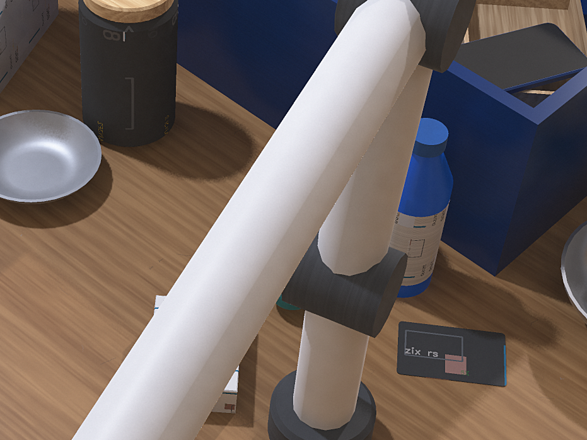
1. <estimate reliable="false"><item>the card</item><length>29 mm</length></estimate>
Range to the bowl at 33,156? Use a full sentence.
The distance between the lens and the bowl at 33,156 is 1209 mm.
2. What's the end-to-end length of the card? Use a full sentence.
The span of the card along its longest direction is 86 mm.
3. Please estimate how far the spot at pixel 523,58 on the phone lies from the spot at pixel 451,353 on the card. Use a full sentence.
Measured in 3D, the distance from the spot at pixel 523,58 on the phone to the spot at pixel 451,353 on the card is 325 mm.
